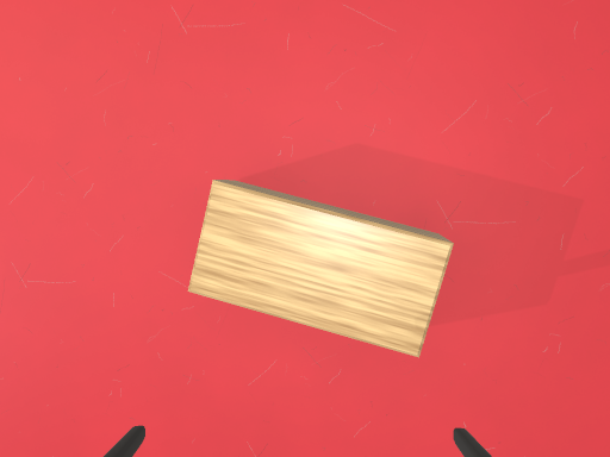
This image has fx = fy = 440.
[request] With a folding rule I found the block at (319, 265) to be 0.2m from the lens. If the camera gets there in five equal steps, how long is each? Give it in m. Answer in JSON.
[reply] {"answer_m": 0.04}
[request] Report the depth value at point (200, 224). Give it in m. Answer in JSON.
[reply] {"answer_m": 0.245}
